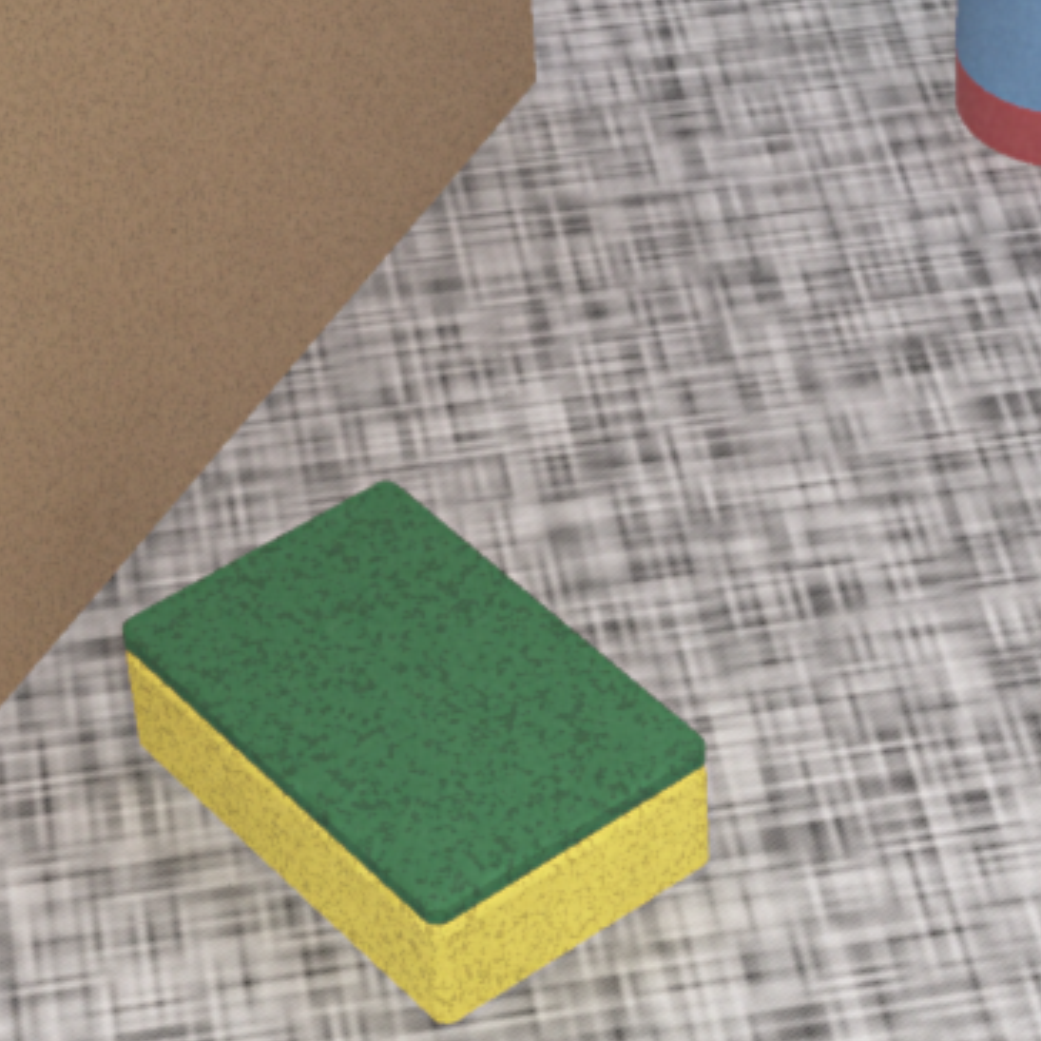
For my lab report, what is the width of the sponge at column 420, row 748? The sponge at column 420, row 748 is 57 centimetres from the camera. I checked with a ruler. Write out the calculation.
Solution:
Depth ≈ 57.0 cm (from the question)
Edges: (285, 881), (542, 605)
Size in the image = √((542 - 285)² + (881 - 605)²) = 377 px
Focal length ≈ 4310 px
Real size = depth · size in the image / focal length = 57.0 · 377 / 4310 = 5.0 cm
